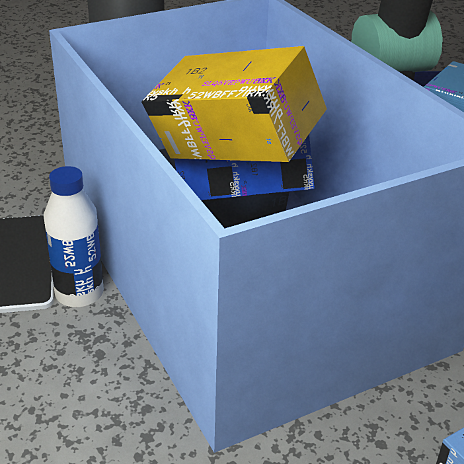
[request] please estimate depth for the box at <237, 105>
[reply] Its depth is about 24in.
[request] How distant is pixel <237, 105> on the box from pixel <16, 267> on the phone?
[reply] It's about 12.5in.
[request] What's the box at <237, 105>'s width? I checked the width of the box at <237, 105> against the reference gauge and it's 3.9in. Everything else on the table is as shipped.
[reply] Based on your figure, 3.9in.
